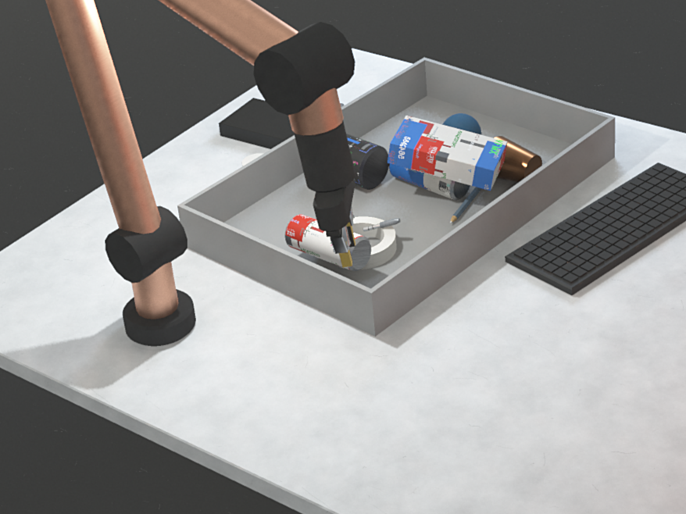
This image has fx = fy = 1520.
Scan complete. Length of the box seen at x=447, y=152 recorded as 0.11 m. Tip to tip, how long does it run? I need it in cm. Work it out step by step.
Real span = 11.0 cm (your figure)
So the length is 11.0 cm.
